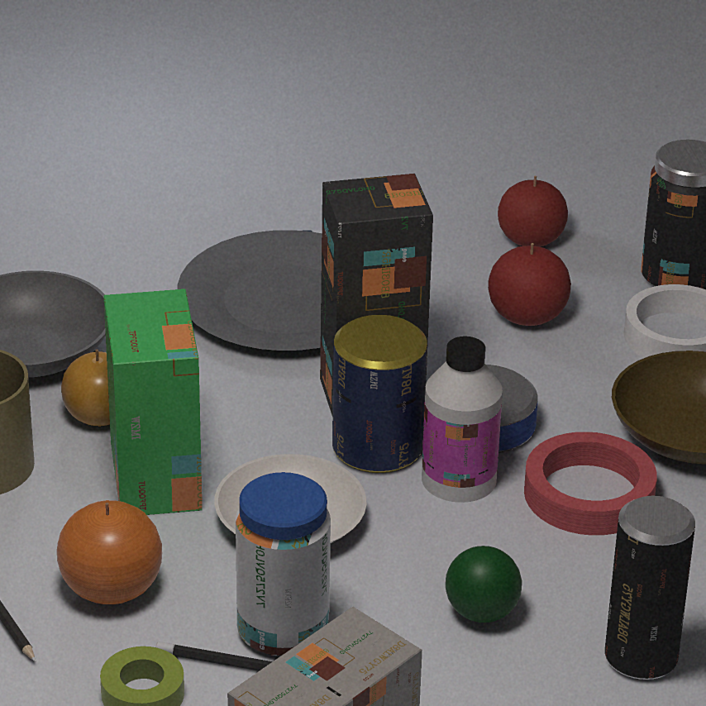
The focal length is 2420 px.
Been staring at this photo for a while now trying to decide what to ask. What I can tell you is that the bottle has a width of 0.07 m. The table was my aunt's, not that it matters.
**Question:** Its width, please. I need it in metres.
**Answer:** 0.07 m

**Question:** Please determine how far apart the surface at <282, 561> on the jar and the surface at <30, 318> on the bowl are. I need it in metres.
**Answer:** 0.59 m

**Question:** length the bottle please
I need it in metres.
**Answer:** 0.16 m

